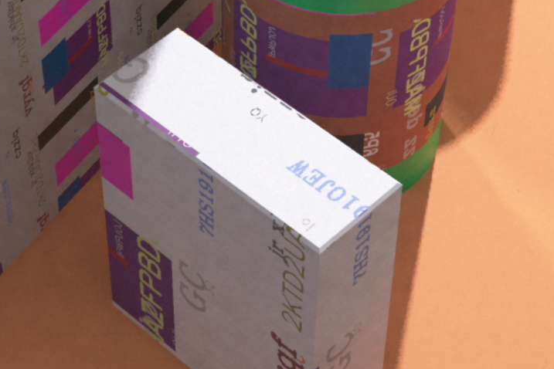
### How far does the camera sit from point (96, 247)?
About 49.1 centimeters.

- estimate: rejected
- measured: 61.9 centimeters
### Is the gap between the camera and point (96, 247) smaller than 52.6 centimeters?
No.

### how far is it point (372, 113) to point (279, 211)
Straight line: 11.2 centimeters.

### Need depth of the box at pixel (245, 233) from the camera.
The camera is 50.6 centimeters from the box at pixel (245, 233).

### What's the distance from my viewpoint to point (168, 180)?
The camera is 52.1 centimeters from point (168, 180).

